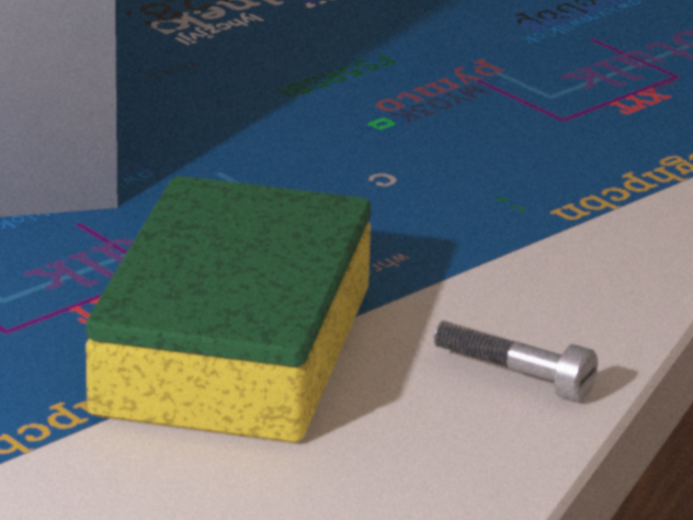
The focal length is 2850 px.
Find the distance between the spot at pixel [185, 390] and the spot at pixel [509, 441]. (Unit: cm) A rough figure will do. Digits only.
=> 9
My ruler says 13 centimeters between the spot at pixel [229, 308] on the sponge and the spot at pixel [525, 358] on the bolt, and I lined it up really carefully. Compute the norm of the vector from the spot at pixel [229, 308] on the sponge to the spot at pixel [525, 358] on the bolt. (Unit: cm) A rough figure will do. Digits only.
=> 13
